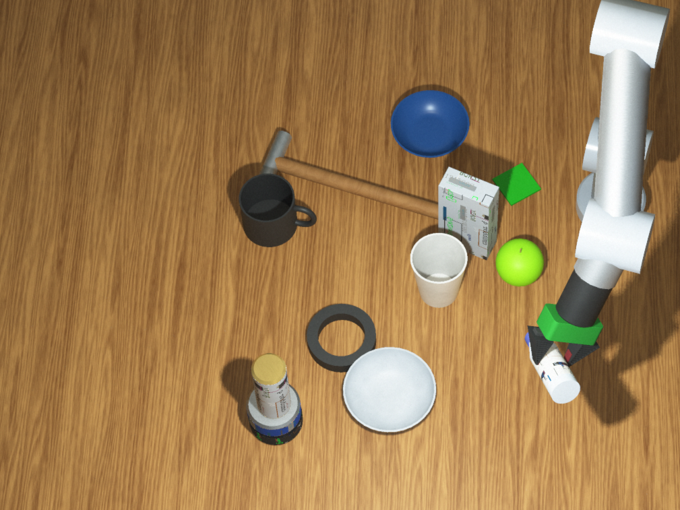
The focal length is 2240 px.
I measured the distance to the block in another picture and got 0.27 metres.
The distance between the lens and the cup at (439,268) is 3.66 metres.
